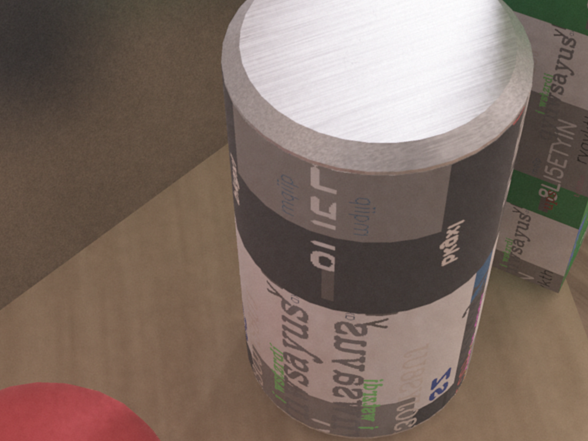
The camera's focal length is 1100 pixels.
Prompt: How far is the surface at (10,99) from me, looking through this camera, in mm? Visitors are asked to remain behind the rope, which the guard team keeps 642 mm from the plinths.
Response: 288

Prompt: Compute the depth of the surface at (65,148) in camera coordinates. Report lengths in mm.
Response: 315

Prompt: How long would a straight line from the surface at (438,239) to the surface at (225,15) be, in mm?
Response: 130

